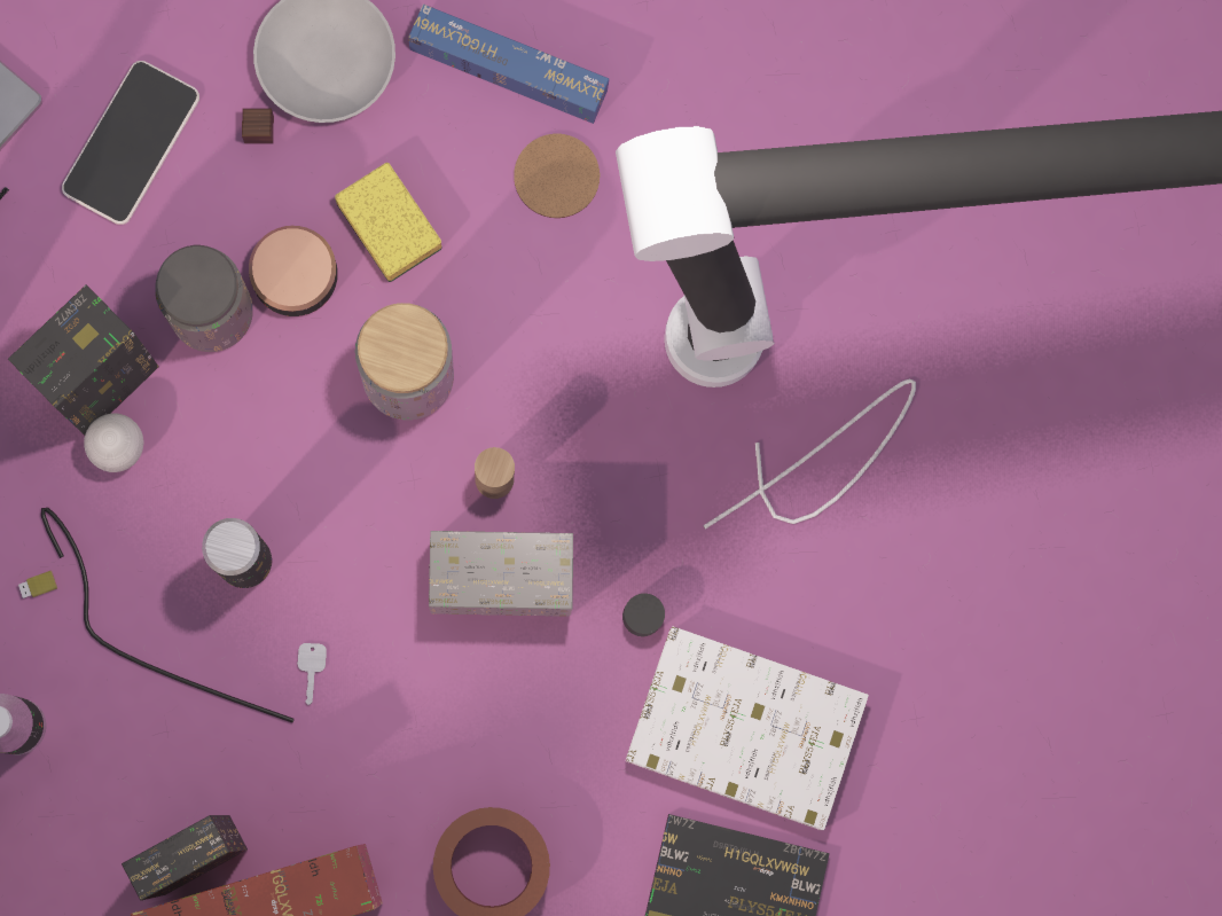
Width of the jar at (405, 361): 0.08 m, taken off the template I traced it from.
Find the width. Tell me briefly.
The true width of the jar at (405, 361) is 0.08 m.
